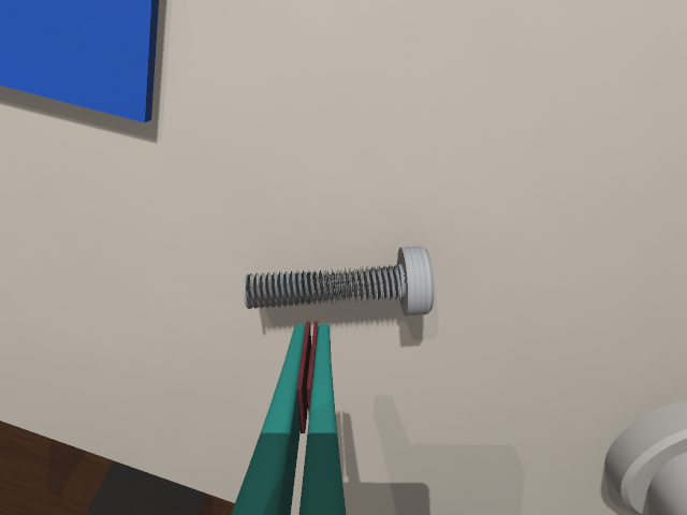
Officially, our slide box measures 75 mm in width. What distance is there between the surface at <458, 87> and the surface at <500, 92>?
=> 17 mm or so.
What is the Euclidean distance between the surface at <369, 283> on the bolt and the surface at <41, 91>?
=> It comes to 142 mm.
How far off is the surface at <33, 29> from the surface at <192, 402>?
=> Roughly 183 mm.
